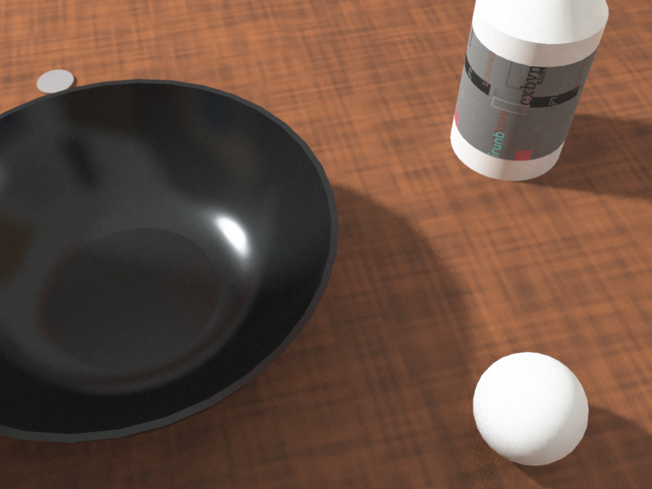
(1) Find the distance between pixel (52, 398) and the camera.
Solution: 30.3 cm
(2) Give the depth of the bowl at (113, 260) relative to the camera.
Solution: 35.9 cm
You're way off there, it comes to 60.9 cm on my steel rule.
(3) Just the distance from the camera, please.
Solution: 60.9 cm
